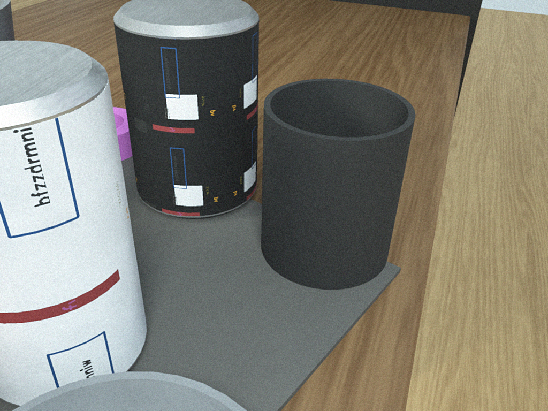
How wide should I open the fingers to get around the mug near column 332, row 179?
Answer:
Just about 0.065m.
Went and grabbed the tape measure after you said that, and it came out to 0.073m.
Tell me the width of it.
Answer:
0.073m wide.
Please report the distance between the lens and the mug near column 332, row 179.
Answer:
It's 0.252m away.
